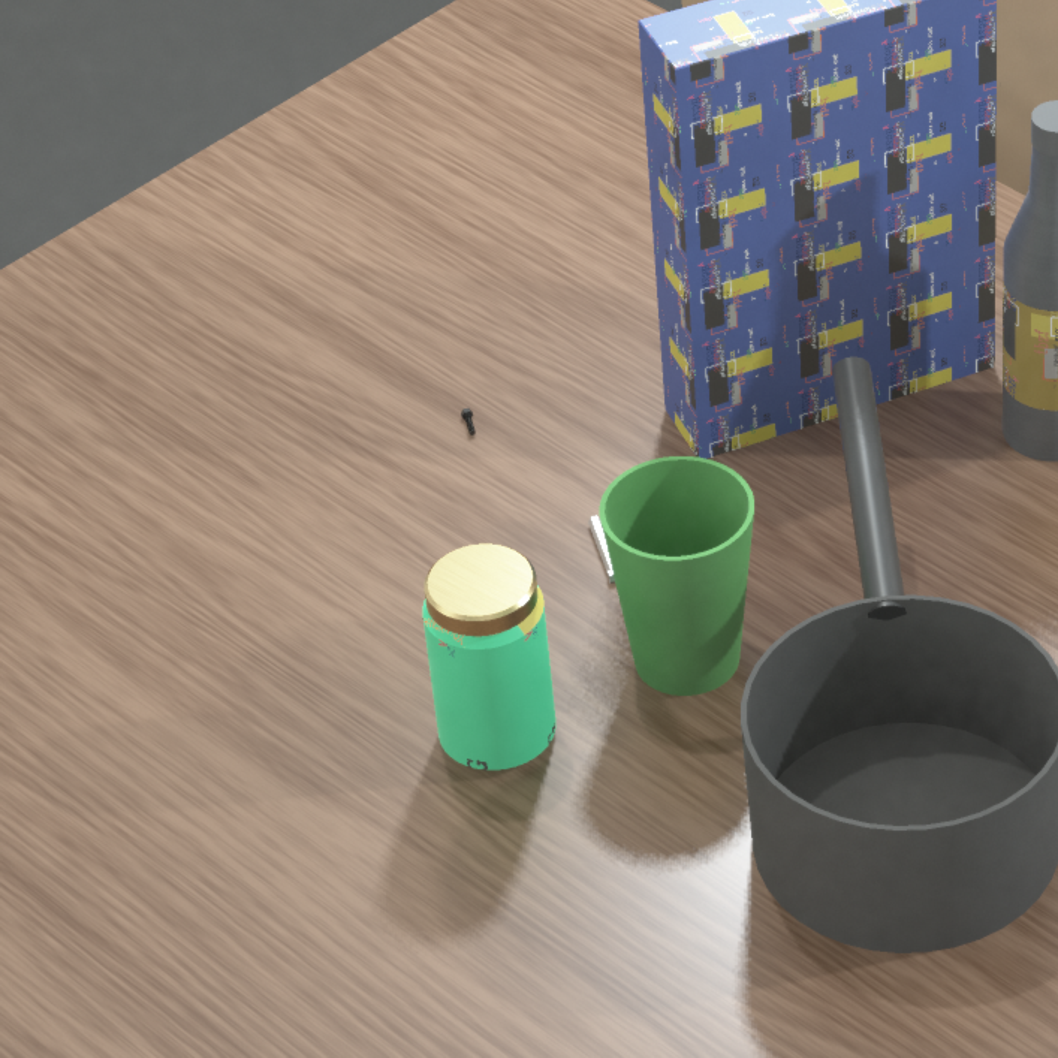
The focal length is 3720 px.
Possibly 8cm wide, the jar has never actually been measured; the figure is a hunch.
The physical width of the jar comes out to 6cm.
